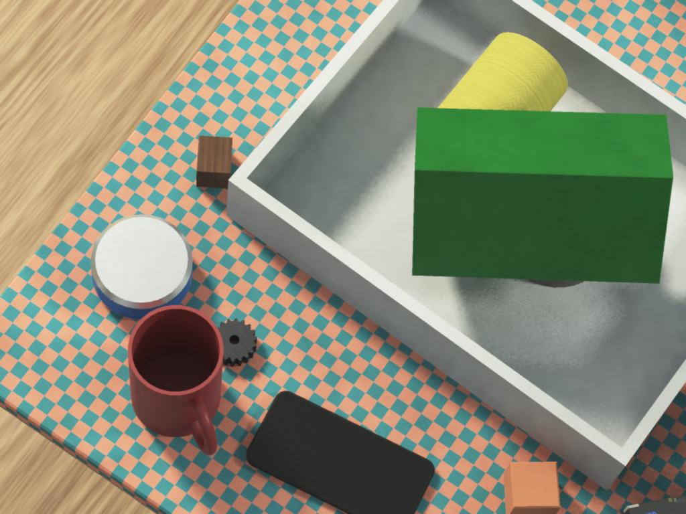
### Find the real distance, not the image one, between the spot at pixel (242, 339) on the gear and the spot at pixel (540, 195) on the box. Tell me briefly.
They're about 0.28 m apart.

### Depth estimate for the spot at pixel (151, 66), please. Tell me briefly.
It's 2.53 m away.

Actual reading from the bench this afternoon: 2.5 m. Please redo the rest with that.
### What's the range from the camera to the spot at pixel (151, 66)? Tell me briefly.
According to the information above, 2.5 m.

